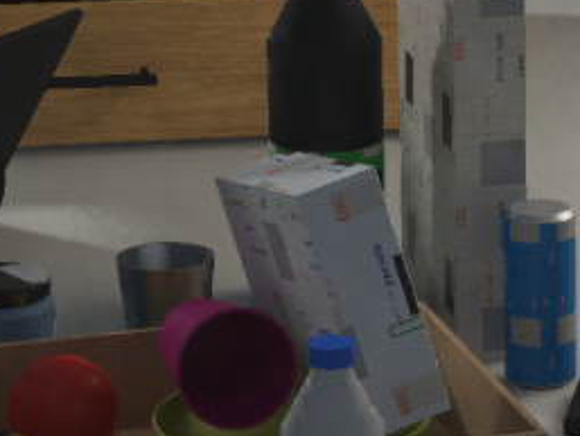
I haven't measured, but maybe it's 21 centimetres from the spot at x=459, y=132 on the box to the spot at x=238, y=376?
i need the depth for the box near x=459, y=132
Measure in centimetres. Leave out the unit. 287
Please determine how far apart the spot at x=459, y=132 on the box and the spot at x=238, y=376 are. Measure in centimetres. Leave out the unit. 28
